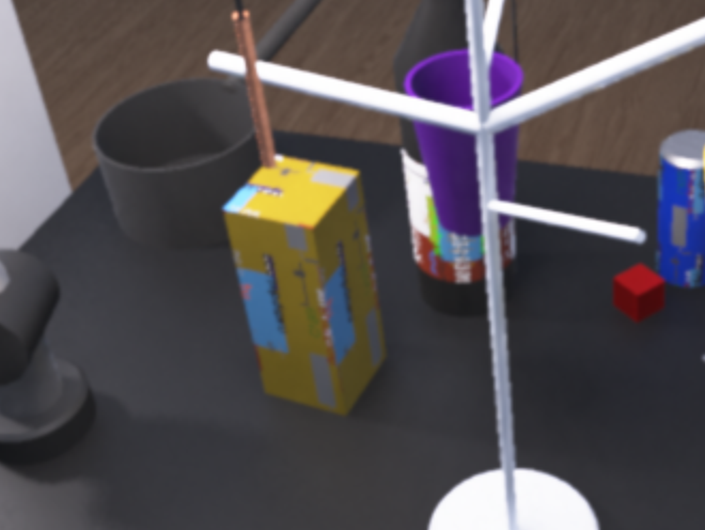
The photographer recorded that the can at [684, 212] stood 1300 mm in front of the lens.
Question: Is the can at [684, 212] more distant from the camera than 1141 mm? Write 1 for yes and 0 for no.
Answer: 1

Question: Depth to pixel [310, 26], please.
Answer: Roughly 4306 mm

